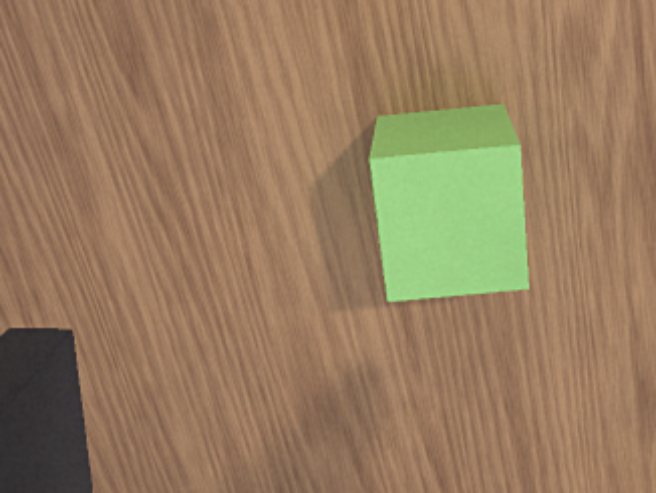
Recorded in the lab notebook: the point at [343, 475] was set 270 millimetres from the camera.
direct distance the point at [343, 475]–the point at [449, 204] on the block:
116 millimetres.
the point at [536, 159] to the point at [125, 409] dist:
144 millimetres.
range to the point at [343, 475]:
270 millimetres.
